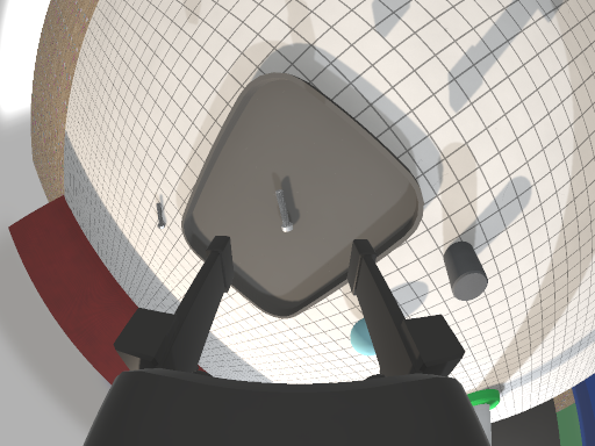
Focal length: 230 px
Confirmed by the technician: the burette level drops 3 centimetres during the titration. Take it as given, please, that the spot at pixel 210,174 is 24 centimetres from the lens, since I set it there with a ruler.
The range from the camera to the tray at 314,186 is 21 centimetres.
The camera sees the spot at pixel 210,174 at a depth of 24 centimetres.
